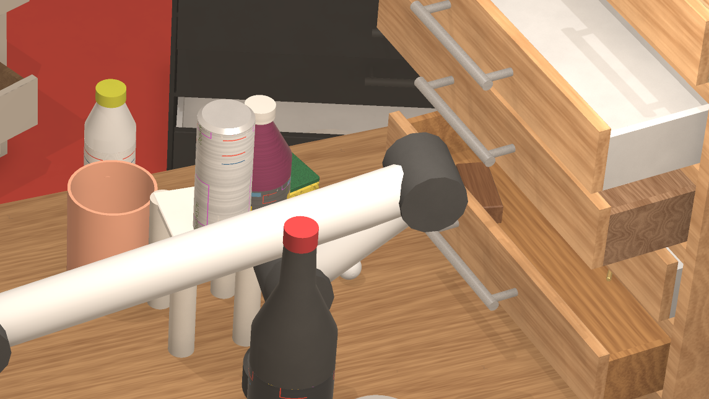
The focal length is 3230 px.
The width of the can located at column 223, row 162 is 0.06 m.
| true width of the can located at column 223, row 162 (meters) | 0.06 |
